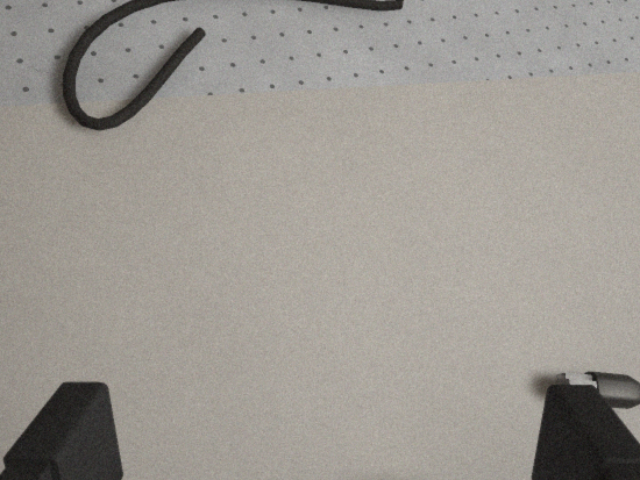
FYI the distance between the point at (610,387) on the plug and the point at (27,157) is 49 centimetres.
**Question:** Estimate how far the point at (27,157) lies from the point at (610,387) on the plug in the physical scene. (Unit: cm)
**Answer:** 49 centimetres

